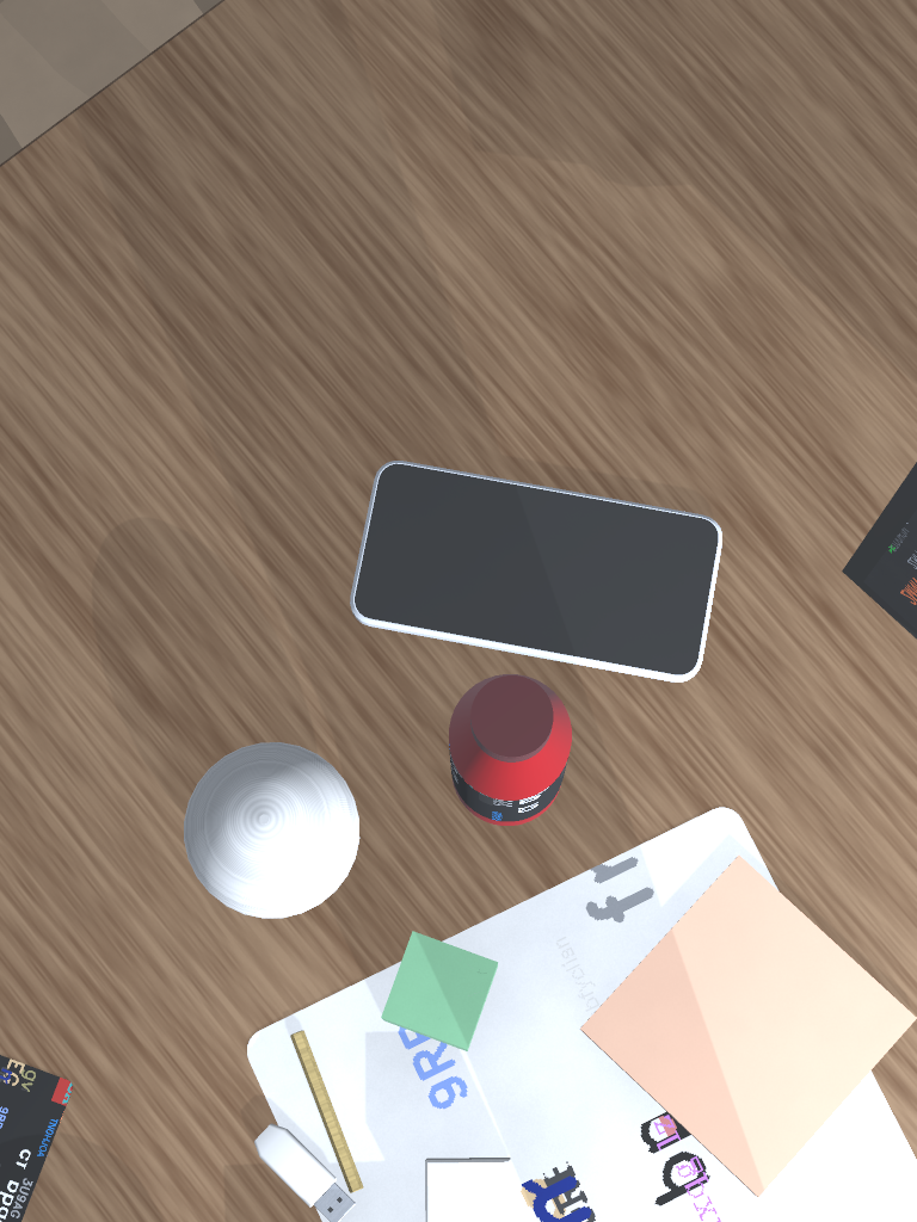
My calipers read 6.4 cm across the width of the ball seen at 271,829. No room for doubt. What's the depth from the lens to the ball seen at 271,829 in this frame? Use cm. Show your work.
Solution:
Physical size ≈ 6.4 cm (given)
Opposite edges: (193, 869), (350, 791)
Size in the image = √((350 - 193)² + (869 - 791)²) = 175 px
Focal length ≈ 2260 px
Distance = focal length · physical size / size in the image = 2260 · 6.4 / 175 = 82.7 cm
